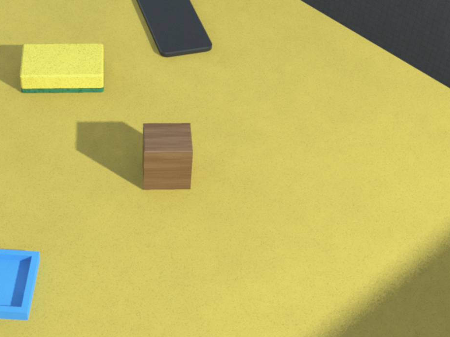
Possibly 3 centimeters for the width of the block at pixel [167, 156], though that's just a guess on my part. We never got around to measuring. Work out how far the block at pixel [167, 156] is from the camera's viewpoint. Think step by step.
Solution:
Real span ≈ 5.2 cm
Edges: (142, 156), (192, 156)
Span in pixels = 192 - 142 = 50 px
Focal length ≈ 910 px
Distance = focal length * real span / span in pixels = 910 * 5.2 / 50 = 94.6 cm
